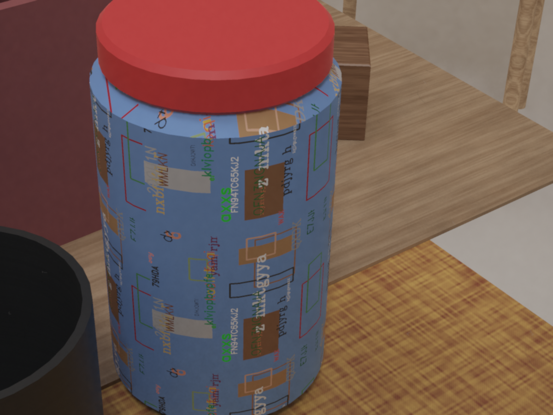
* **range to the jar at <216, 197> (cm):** 33
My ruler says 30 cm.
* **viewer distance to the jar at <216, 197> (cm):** 30
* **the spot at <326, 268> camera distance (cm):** 35
